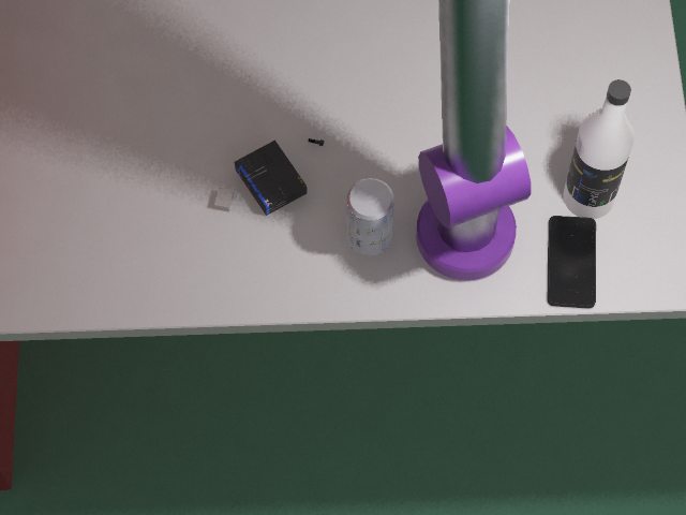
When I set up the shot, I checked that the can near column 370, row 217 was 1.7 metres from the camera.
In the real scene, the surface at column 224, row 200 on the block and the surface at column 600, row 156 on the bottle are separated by 0.4 metres, point to point.
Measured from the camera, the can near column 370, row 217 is 1.7 metres away.
